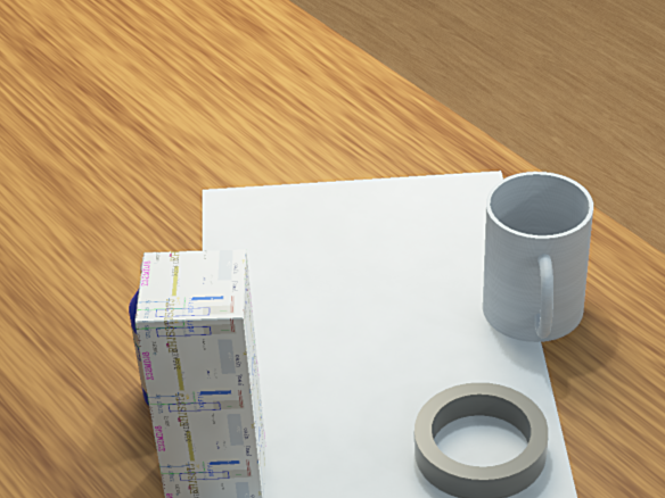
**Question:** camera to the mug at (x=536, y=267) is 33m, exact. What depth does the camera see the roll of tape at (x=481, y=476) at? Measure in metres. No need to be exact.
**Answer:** Around 1.14m

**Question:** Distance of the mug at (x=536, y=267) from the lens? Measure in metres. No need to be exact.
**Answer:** About 1.23m, going by the photo. Is 33m a typo?

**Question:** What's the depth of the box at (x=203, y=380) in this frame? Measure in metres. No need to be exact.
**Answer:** Around 1.05m

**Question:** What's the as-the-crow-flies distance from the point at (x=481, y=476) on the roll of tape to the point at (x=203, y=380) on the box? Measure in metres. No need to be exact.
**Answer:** Around 0.22m

